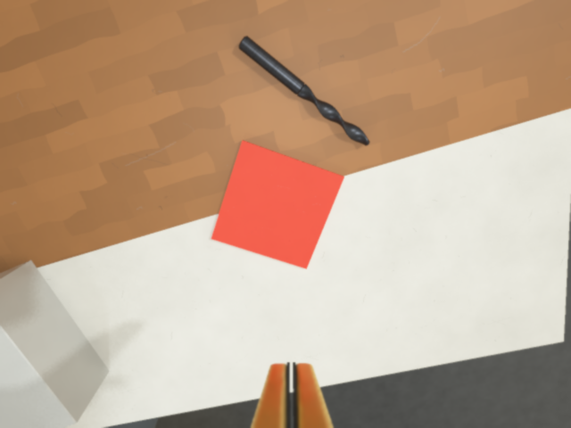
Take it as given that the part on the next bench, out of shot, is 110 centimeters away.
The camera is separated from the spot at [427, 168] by 28 centimeters.
